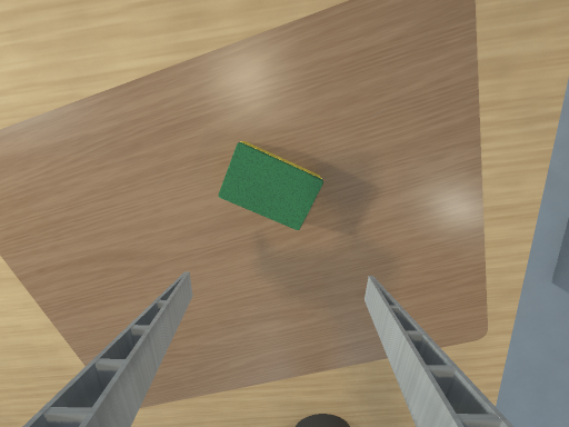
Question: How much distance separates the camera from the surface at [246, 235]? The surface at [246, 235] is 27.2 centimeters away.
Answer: 27.2 centimeters

